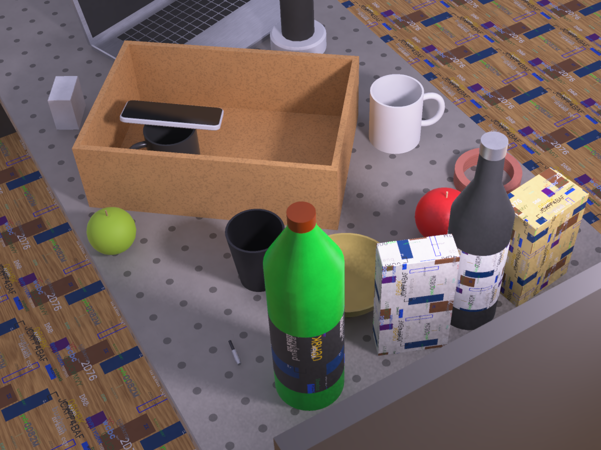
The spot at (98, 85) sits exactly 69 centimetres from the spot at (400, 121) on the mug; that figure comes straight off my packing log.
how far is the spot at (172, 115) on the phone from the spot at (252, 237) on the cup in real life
Straight line: 30.8 centimetres.

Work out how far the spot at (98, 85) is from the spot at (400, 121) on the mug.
Straight line: 69 centimetres.

